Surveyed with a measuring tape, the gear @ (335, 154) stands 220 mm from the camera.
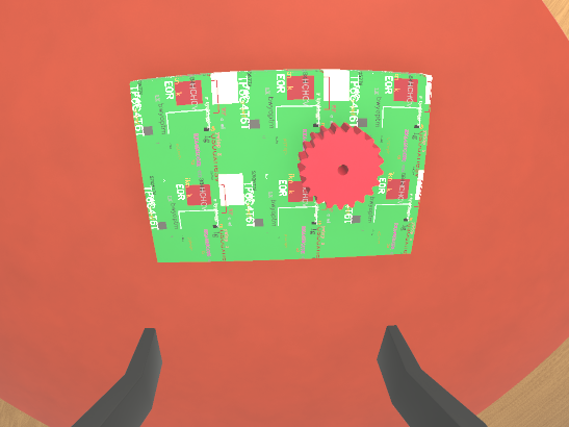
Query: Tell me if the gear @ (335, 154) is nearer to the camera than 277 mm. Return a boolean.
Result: true
